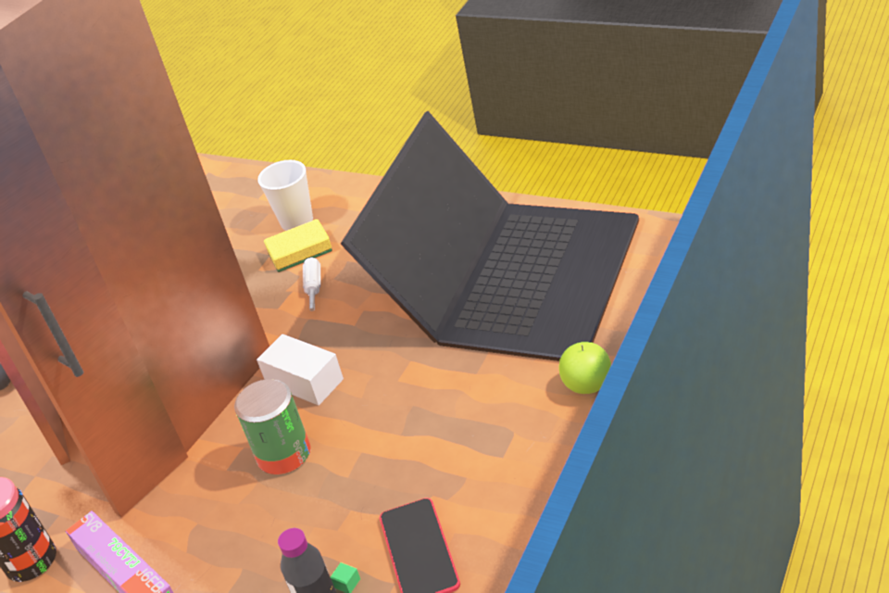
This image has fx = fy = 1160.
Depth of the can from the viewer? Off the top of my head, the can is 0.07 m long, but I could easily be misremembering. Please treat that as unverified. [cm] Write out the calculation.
Physical size ≈ 12.5 cm
Edge pixels: (255, 382), (289, 471)
Apparent size = √((289 − 255)² + (471 − 382)²) = 95 px
Distance = focal length × physical size ÷ apparent size = 1160 × 12.5 ÷ 95 = 152.6 cm
